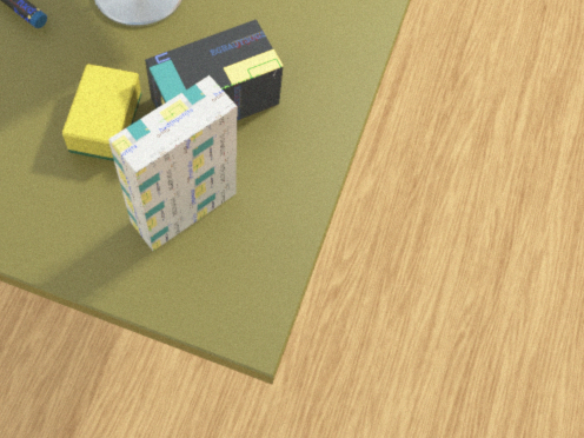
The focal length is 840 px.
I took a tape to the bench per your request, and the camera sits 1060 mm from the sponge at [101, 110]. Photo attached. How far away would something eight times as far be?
That comes to 8480 mm.
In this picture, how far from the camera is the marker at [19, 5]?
That's 1151 mm.
